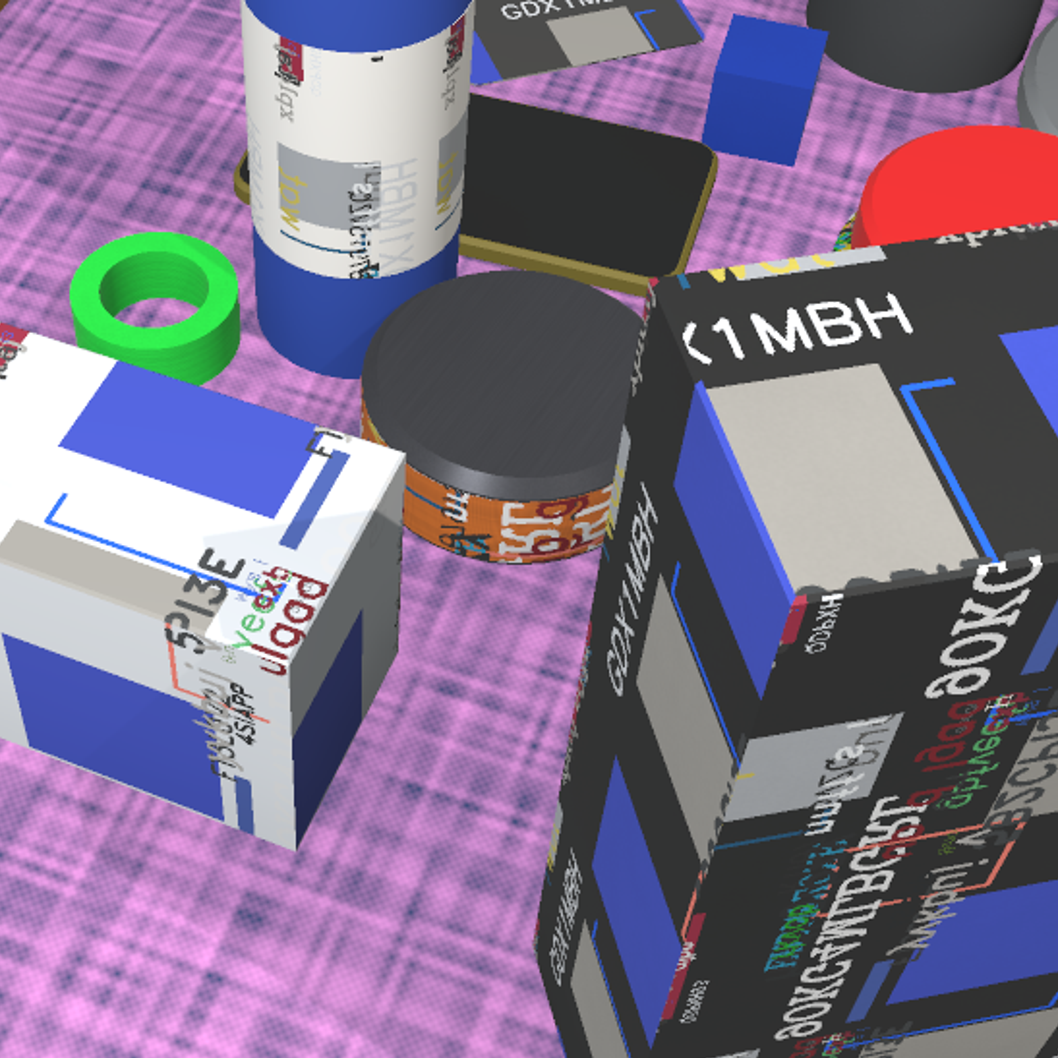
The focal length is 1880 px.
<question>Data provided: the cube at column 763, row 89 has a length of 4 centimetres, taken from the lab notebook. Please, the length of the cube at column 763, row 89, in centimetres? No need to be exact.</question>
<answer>4 centimetres end to end.</answer>
